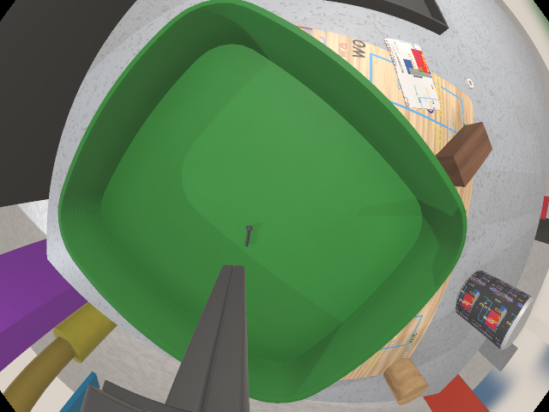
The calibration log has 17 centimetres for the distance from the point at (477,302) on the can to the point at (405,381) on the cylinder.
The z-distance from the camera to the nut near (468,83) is 18 centimetres.
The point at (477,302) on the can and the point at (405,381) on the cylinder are 17 centimetres apart.
